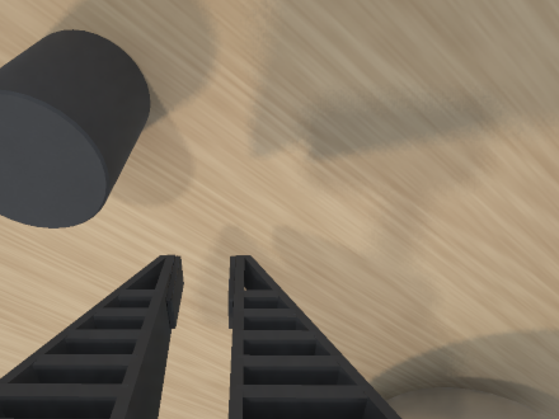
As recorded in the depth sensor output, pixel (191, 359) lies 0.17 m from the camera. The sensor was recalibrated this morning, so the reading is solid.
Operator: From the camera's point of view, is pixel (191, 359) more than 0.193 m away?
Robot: no
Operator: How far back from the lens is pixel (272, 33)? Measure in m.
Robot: 0.085
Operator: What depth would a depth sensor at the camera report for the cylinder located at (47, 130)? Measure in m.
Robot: 0.062
